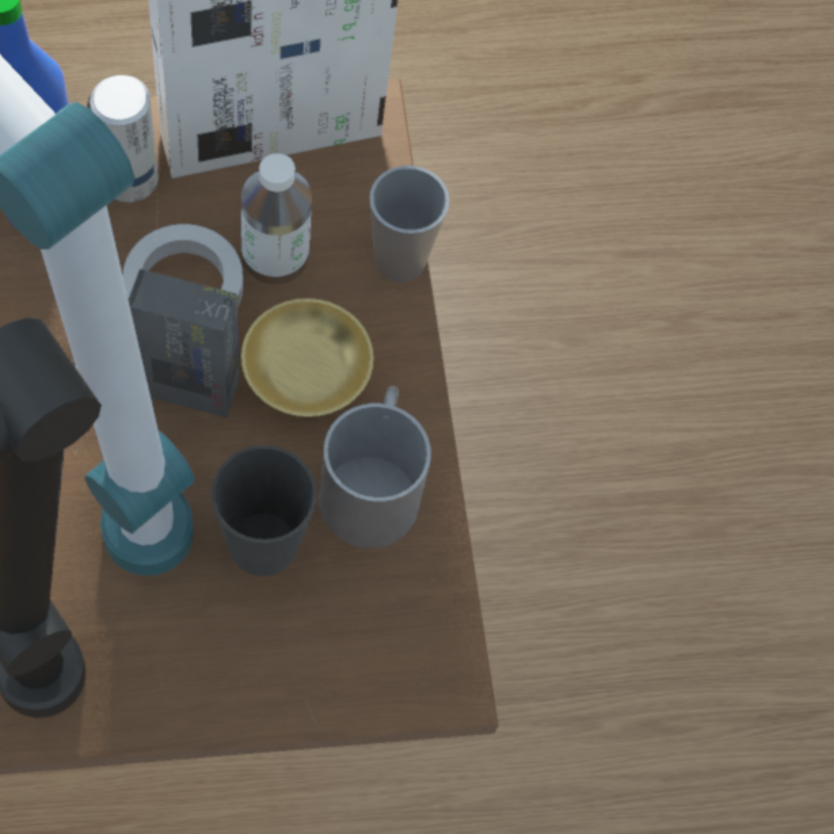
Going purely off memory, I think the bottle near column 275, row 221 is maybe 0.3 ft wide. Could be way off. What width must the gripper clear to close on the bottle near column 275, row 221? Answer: Approximately 0.2 ft
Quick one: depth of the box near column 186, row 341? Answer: Approximately 4.4 ft
